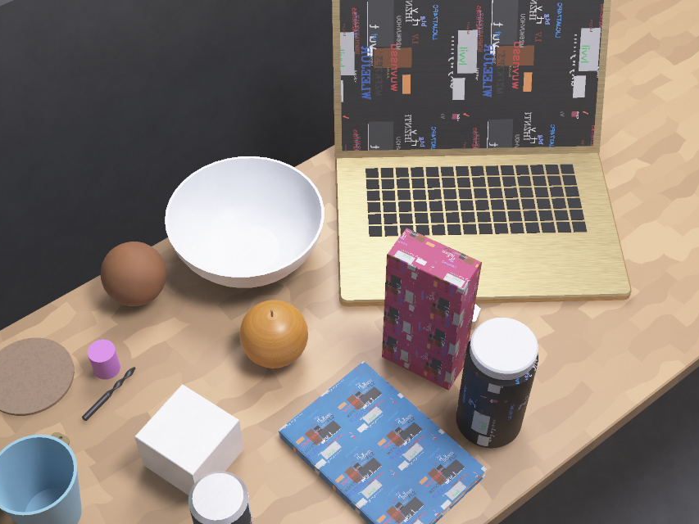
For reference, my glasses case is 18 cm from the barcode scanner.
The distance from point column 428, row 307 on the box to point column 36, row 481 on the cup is 43.1 cm.
